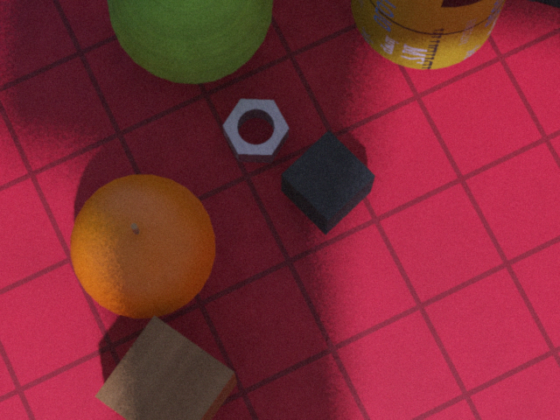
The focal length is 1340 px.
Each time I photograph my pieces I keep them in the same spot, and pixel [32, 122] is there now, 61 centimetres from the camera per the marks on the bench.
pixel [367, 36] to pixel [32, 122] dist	16 centimetres
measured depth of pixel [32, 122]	61 centimetres
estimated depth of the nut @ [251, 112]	60 centimetres
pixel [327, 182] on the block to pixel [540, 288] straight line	11 centimetres
